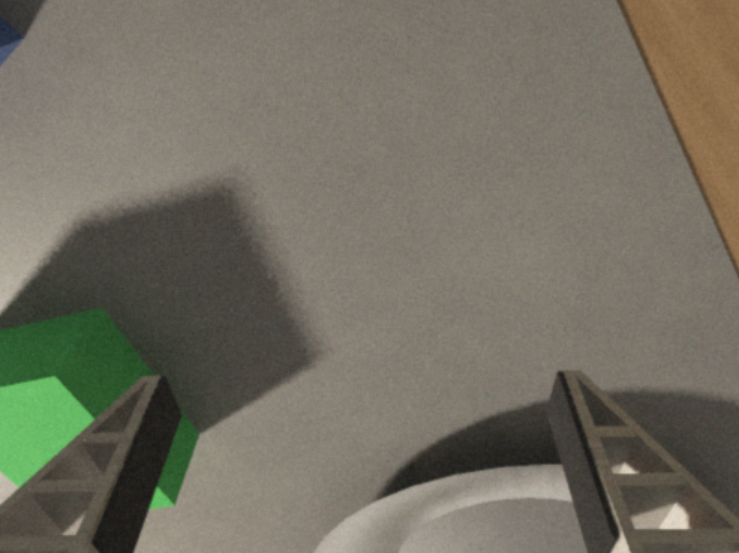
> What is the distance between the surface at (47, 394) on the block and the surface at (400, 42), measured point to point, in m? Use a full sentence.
The direct distance between the surface at (47, 394) on the block and the surface at (400, 42) works out to 0.153 m.
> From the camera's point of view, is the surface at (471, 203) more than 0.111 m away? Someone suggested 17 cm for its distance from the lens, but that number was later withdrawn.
Yes.
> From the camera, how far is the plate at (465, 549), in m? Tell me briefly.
The depth of the plate at (465, 549) is 0.282 m.
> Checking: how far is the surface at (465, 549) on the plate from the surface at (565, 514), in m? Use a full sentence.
The segment joining the surface at (465, 549) on the plate and the surface at (565, 514) has a length of 0.058 m.
